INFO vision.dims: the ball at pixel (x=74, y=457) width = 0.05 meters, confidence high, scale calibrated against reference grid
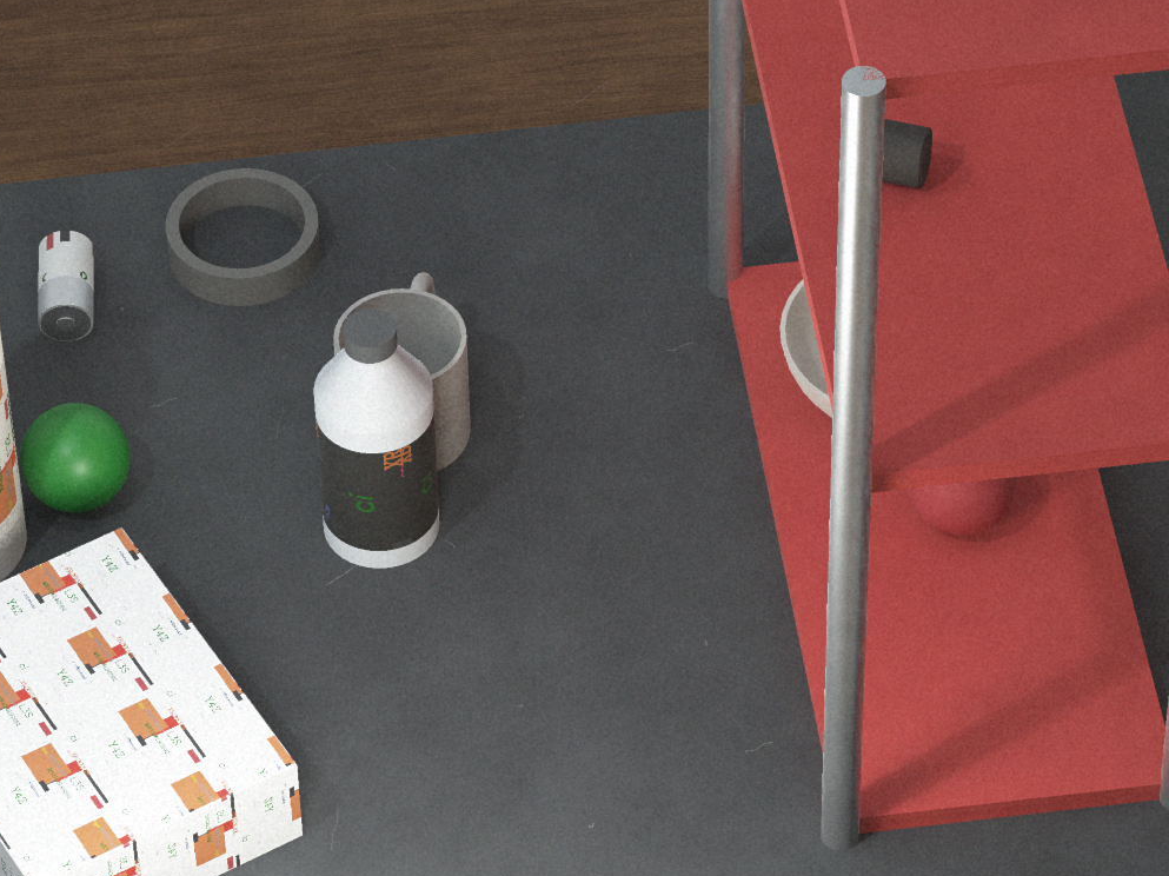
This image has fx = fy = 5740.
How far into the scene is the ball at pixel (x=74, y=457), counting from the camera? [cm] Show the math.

True size = 5.0 cm (from the question)
Edges: (36, 495), (113, 419)
Size in pixels = √((113 − 36)² + (495 − 419)²) = 108 px
Depth = focal length × true size / size in pixels = 5740 × 5.0 / 108 = 265.7 cm
